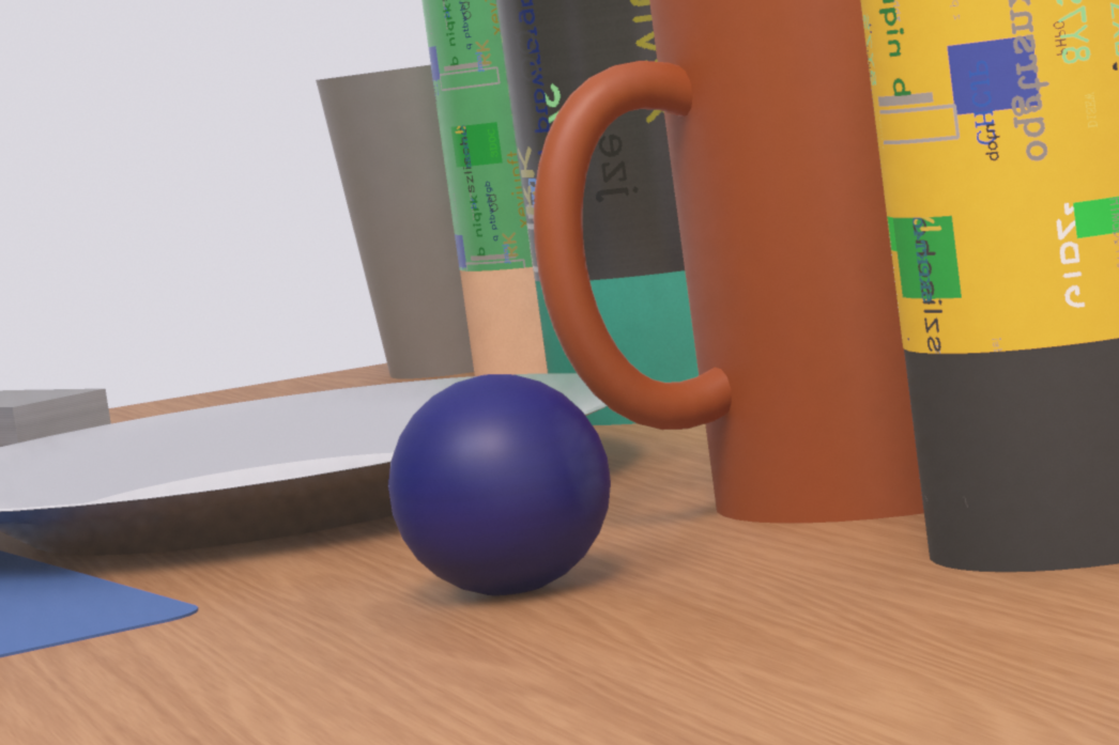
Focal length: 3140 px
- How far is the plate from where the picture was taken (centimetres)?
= 83.4
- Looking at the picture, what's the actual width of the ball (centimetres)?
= 4.2
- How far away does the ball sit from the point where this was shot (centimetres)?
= 58.6
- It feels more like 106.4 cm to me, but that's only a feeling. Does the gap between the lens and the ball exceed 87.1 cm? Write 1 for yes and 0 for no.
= 0
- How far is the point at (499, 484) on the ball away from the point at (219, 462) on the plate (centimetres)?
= 26.3
